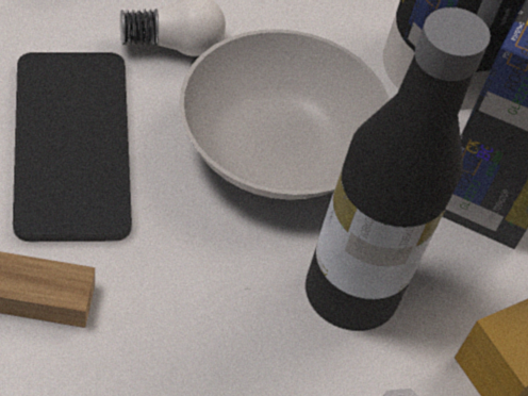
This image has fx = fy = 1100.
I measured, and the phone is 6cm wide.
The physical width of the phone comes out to 6cm.
